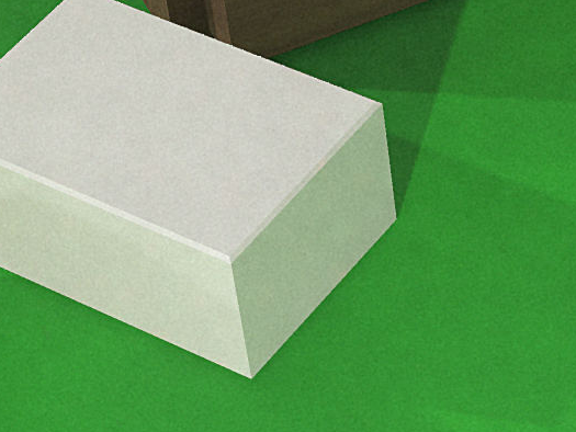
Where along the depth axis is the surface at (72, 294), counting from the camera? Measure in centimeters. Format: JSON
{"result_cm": 56.7}
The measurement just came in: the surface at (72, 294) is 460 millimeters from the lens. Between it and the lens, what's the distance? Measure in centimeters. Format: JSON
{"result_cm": 46}
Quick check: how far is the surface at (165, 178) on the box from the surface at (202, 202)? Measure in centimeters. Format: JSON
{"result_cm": 0.8}
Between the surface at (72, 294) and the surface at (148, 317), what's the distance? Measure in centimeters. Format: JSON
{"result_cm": 1.5}
